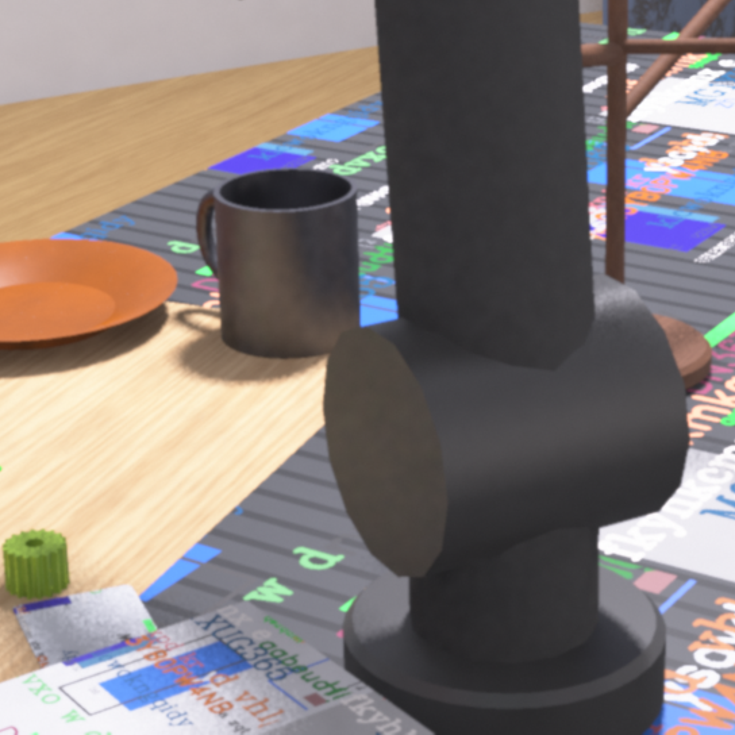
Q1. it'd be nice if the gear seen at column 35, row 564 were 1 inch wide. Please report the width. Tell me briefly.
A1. 1.1 inches

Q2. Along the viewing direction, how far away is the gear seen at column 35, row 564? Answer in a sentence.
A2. Its depth is about 39.1 inches.

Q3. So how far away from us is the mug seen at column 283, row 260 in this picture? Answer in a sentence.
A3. I'd estimate 48.6 inches.

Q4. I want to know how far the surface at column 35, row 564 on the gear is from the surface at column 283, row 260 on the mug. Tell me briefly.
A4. Close to 11.7 inches.

